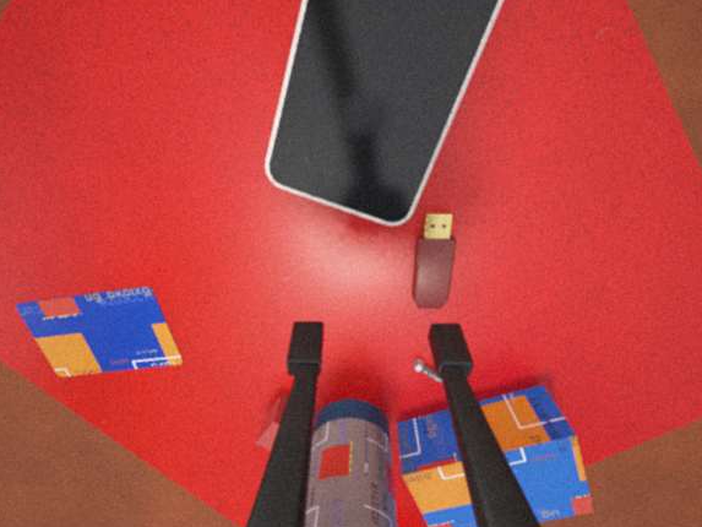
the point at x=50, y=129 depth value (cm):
15.7
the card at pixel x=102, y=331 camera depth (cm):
20
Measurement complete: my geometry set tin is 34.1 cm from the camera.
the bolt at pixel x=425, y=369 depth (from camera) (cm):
19.6
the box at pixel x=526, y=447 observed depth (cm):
17.3
